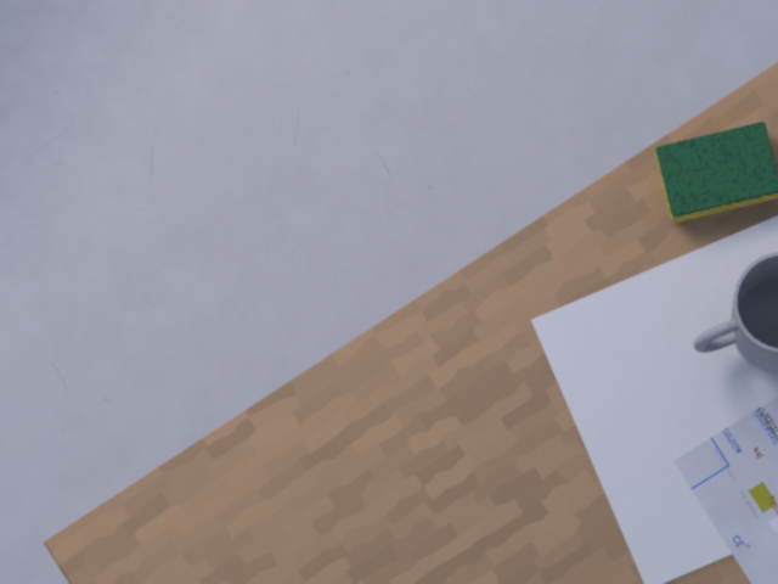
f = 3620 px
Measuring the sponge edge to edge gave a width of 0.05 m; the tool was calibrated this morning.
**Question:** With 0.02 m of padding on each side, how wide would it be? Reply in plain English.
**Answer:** That would be 0.09 m.

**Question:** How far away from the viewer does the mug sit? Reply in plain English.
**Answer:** Depth: 2.3 m.

